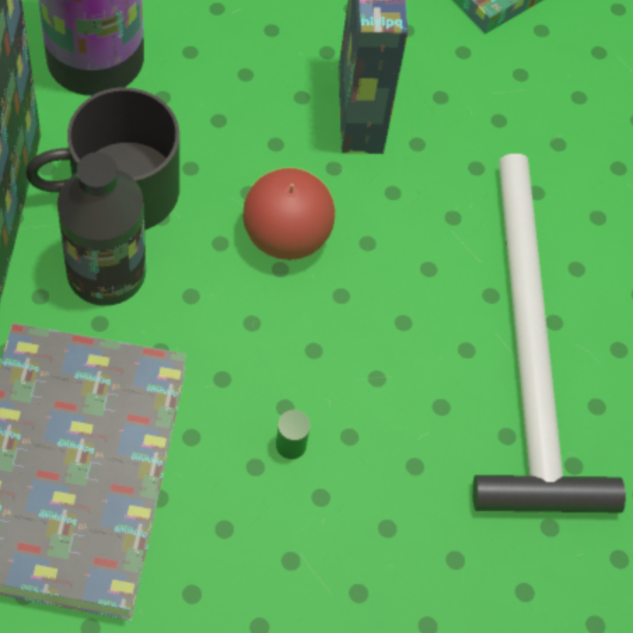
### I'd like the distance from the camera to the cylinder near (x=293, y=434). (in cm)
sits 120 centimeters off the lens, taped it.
120 centimeters.

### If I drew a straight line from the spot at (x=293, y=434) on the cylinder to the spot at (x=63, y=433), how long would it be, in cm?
About 17.5 centimeters.

